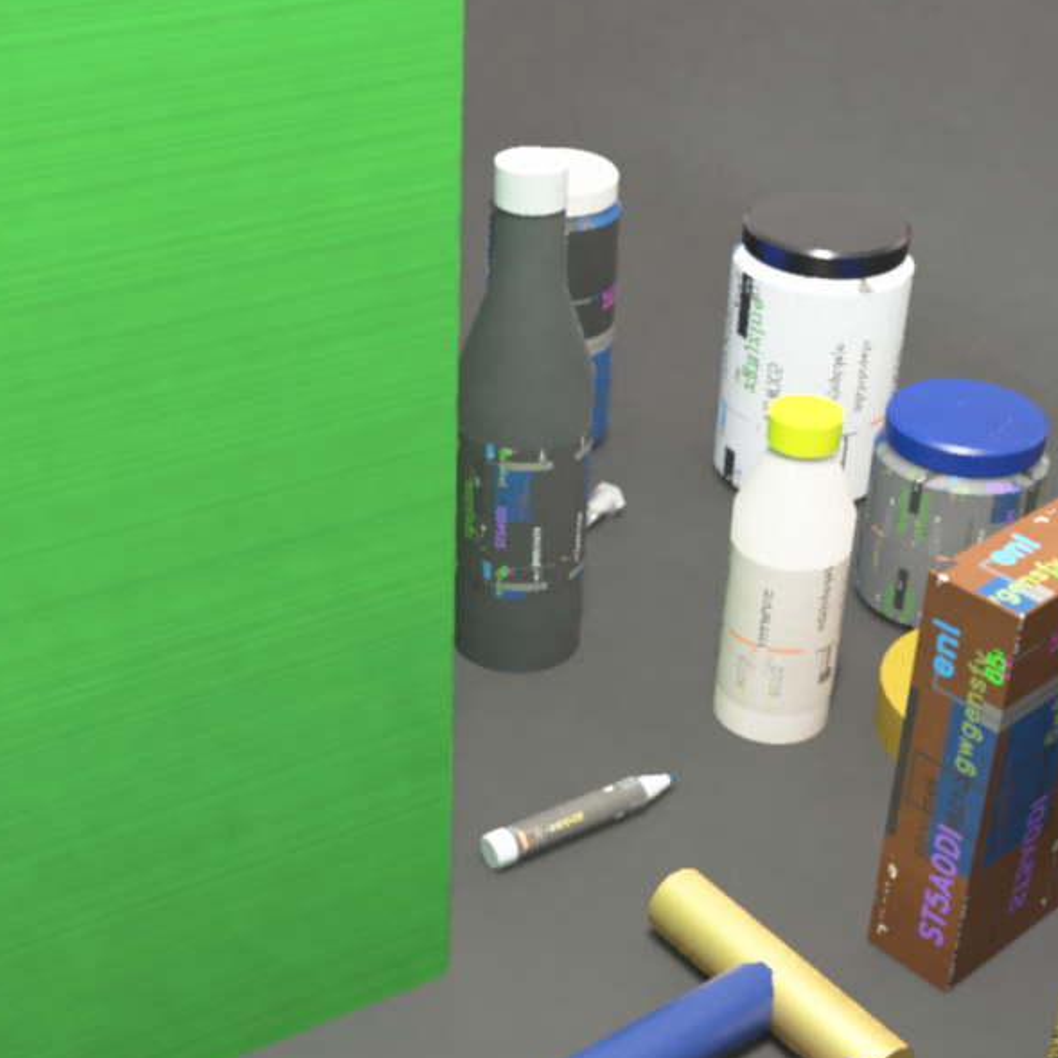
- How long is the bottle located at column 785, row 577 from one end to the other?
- Around 0.153 m, longest side.
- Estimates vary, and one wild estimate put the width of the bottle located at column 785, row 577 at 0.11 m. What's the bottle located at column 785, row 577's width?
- It measures about 0.049 m.
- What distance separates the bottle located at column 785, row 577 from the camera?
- I'd estimate 0.793 m.
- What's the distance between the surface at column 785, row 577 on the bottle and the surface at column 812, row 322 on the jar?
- Roughly 0.199 m in a straight line.
